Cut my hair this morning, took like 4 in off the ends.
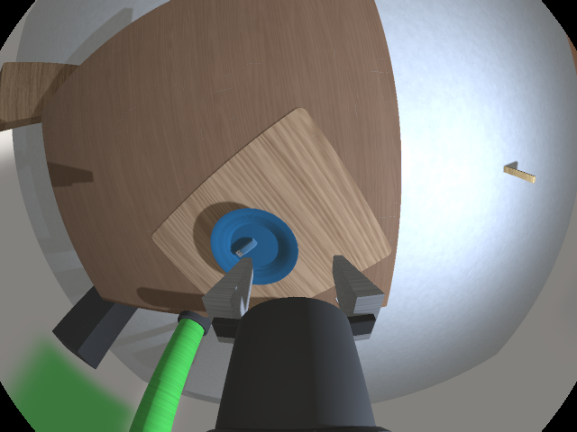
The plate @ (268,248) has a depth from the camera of 14 in.
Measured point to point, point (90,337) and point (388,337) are 95 in apart.
